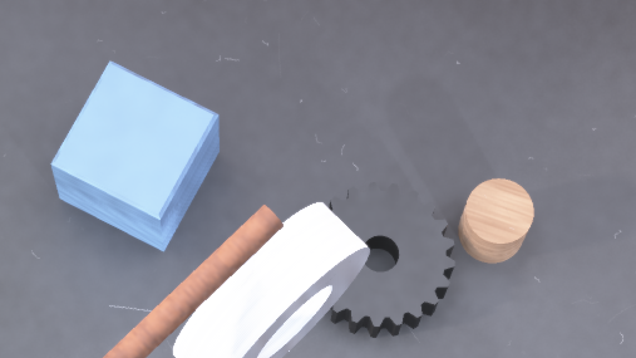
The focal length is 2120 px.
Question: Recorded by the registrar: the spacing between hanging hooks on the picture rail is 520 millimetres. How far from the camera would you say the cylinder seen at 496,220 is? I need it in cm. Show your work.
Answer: Physical size ≈ 2.5 cm
Opposite edges: (465, 205), (525, 235)
Apparent size = sqrt((525 - 465)^2 + (235 - 205)^2) = 67 px
Depth = focal length * physical size / apparent size = 2120 * 2.5 / 67 = 79.1 cm
